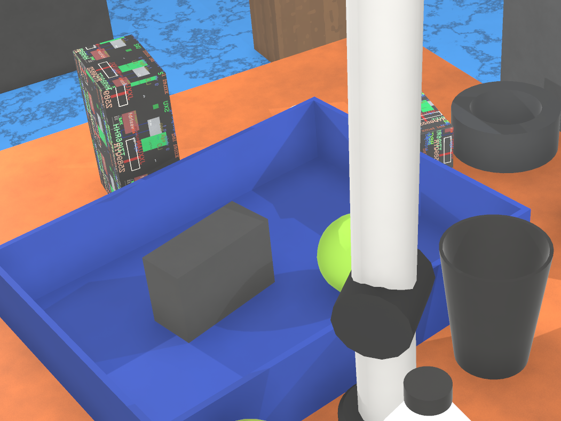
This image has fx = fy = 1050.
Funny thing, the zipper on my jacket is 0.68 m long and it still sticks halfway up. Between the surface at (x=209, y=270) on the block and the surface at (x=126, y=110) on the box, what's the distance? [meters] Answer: 0.2 m.
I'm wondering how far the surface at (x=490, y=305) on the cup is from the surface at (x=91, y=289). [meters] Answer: 0.398 m.
